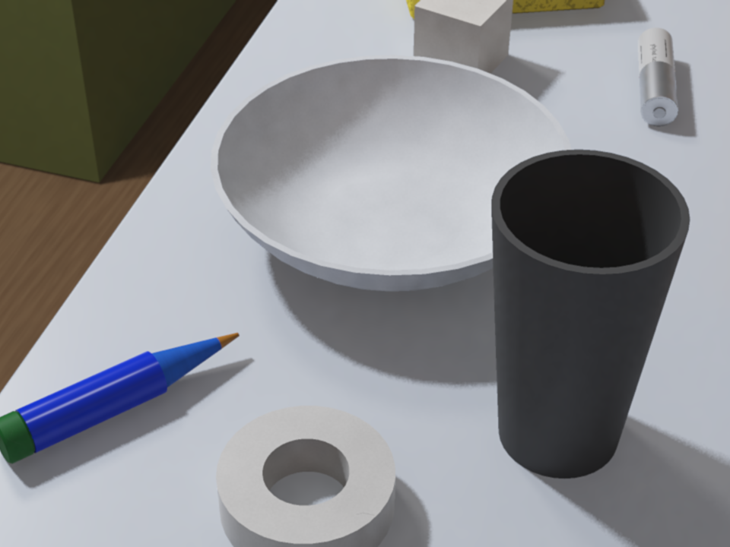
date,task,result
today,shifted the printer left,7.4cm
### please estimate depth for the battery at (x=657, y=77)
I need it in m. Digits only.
0.708

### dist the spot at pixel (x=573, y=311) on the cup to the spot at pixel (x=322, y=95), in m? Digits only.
0.25

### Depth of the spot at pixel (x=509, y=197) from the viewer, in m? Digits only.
0.495

